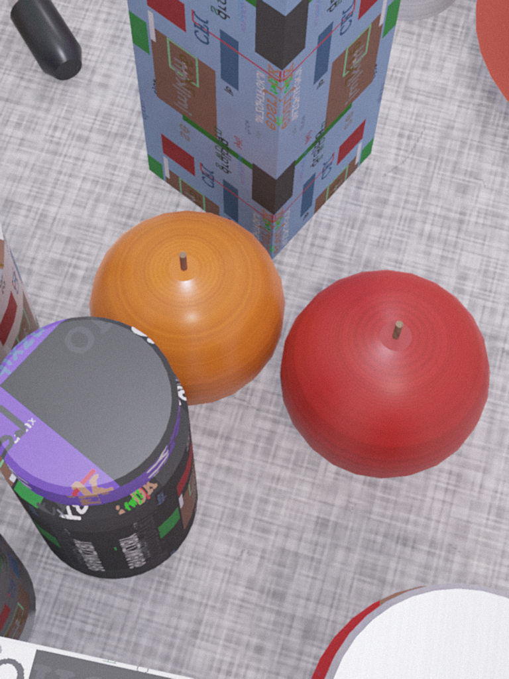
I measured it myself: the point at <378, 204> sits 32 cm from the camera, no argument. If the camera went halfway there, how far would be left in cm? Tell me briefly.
It works out to 16 cm.

